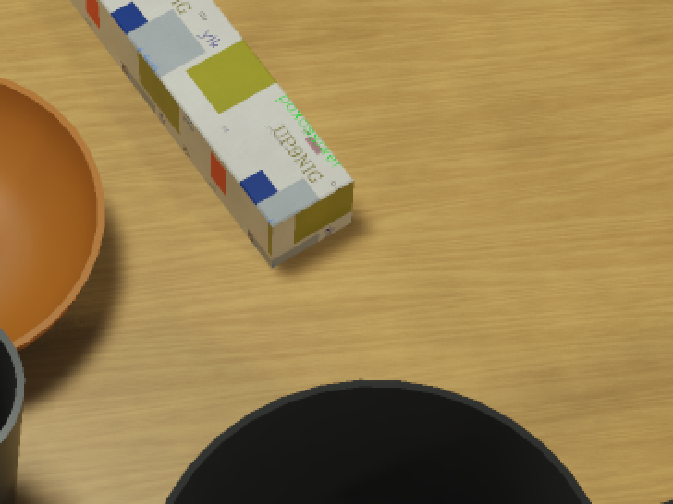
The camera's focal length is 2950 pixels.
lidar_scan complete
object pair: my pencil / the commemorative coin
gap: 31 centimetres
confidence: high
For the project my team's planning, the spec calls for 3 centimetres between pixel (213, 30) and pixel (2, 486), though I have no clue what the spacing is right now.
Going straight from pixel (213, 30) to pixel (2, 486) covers 24 centimetres.
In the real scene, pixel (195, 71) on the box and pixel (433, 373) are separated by 16 centimetres, point to point.
